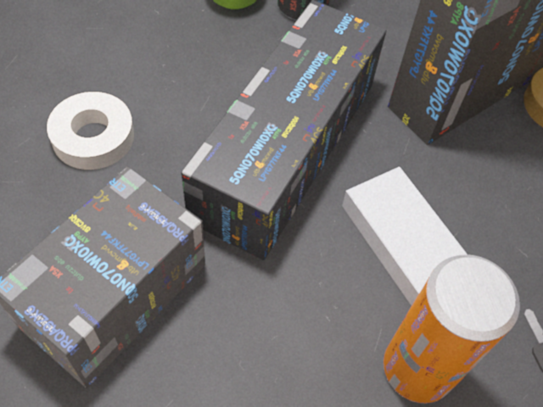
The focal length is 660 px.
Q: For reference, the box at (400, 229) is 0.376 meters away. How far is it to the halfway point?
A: 0.188 meters.
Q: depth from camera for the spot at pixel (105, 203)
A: Approx. 0.337 meters.
